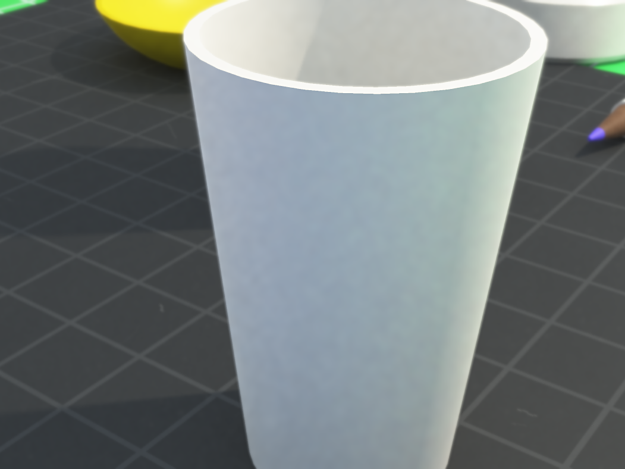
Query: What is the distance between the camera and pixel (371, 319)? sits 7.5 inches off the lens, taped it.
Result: 7.5 inches
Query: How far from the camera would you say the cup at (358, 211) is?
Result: approx. 6.9 inches
